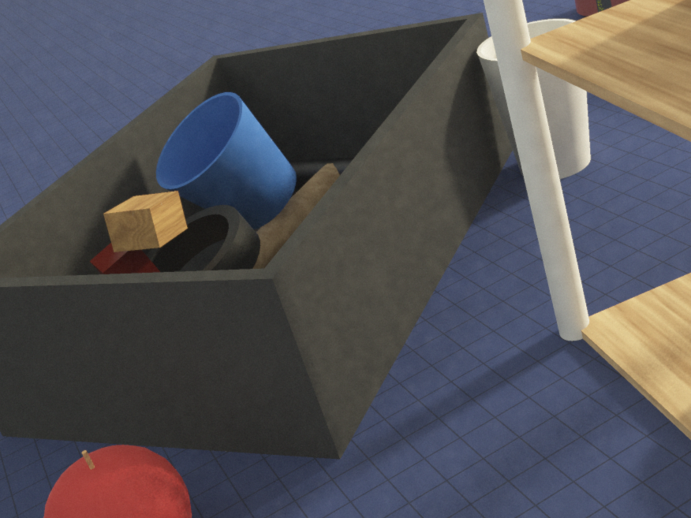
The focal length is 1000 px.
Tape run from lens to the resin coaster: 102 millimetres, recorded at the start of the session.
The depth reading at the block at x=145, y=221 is 644 millimetres.
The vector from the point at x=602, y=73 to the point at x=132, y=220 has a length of 331 millimetres.
